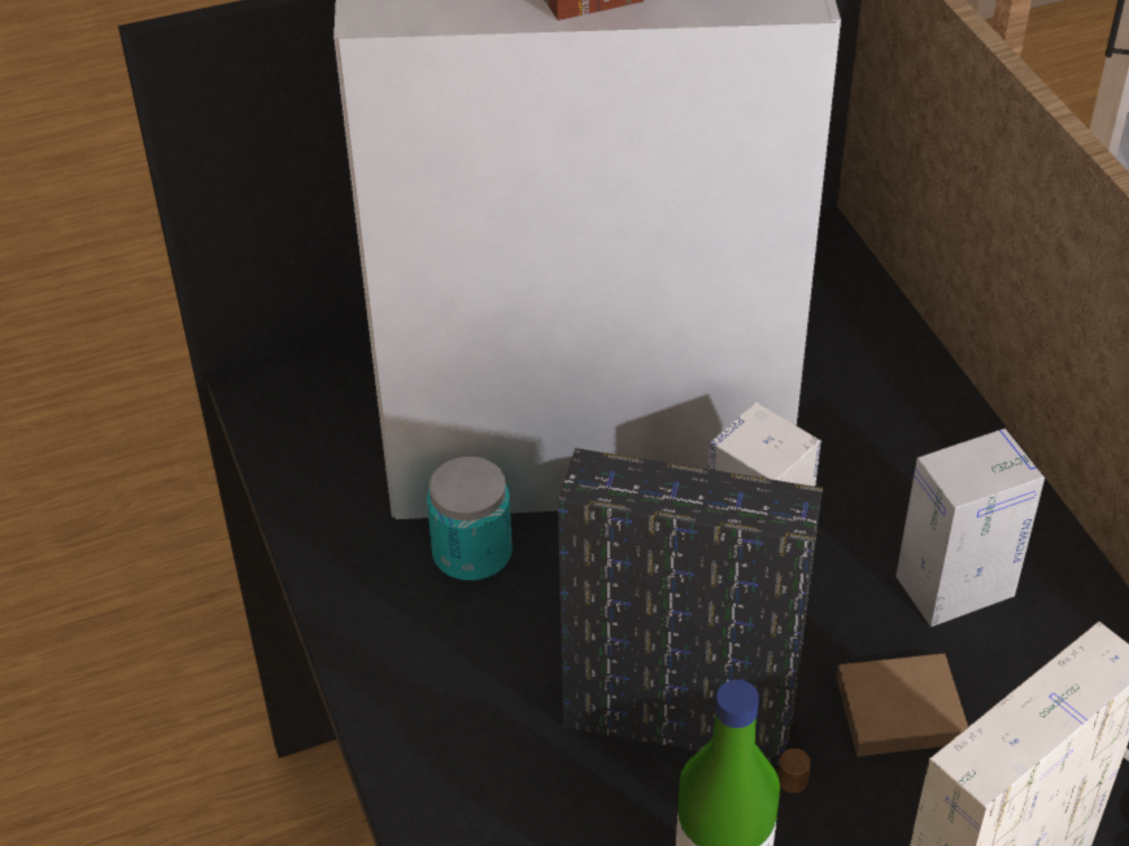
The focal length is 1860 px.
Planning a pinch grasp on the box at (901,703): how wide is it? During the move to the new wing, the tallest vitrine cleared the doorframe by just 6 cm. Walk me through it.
Depth ≈ 166.6 cm
Edge pixels: (844, 711), (958, 697)
Apparent span = √((958 − 844)² + (711 − 697)²) = 115 px
Actual span = depth × apparent span ÷ focal length = 166.6 × 115 ÷ 1860 = 10.3 cm
